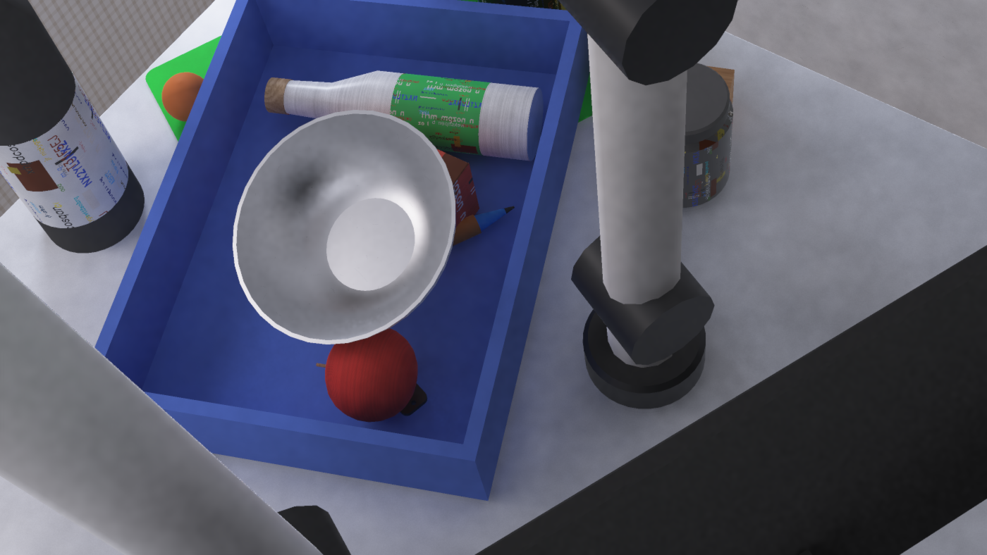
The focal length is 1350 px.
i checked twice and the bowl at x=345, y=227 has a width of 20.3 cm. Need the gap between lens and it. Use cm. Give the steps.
True size ≈ 20.3 cm (your figure)
Edges: (233, 227), (455, 227)
Size in the image = 455 - 233 = 222 px
Depth = focal length * true size / size in the image = 1350 * 20.3 / 222 = 123.4 cm
